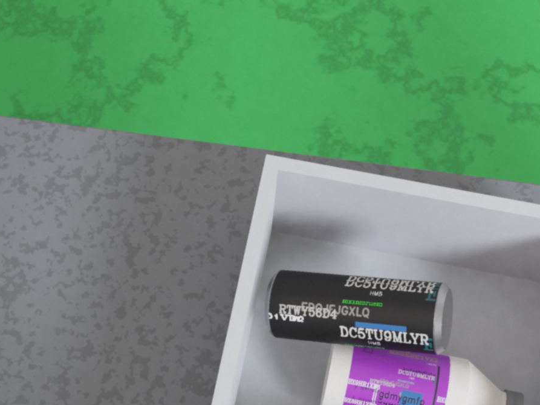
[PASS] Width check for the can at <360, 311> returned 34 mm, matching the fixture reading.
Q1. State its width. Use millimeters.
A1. 34 mm

